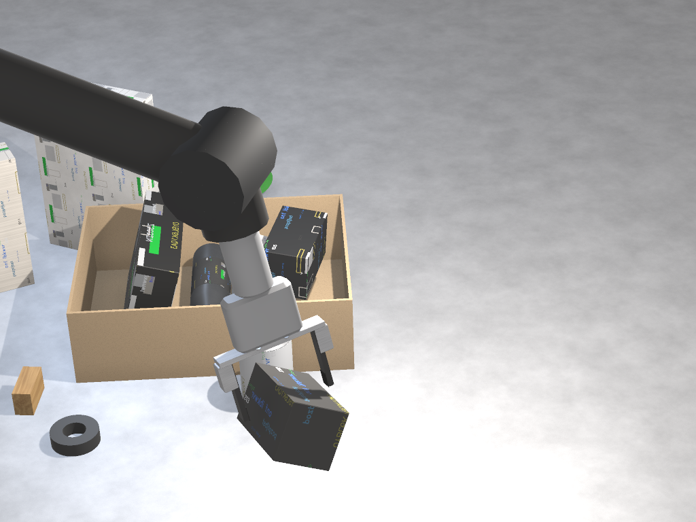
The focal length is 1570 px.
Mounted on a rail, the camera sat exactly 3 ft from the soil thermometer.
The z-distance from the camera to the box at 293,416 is 5.6 ft.
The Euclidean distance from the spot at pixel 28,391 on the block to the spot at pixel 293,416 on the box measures 2 ft.
